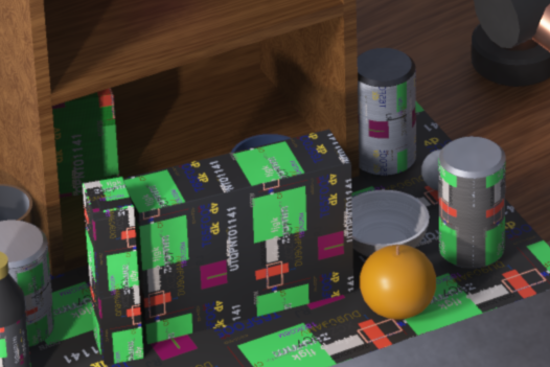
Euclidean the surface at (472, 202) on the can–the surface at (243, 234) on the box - 0.24 m
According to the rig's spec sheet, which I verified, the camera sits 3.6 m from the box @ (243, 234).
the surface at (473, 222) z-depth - 3.68 m
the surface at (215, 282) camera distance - 3.62 m
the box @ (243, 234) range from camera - 3.6 m
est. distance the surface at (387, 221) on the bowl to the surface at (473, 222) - 0.12 m
